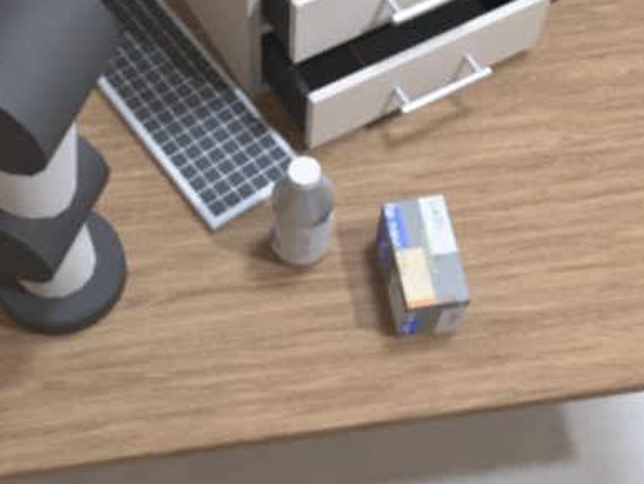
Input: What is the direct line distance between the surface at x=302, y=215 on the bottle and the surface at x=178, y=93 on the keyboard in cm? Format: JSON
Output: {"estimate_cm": 27.3}
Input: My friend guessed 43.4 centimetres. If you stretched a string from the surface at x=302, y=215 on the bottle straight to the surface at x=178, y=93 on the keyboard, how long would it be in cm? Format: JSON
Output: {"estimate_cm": 27.3}
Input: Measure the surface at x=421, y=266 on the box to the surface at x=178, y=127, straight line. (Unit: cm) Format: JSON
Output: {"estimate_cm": 33.5}
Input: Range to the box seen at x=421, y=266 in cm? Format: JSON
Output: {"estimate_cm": 104.7}
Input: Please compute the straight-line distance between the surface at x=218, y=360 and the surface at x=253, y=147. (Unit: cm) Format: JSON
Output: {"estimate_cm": 25.4}
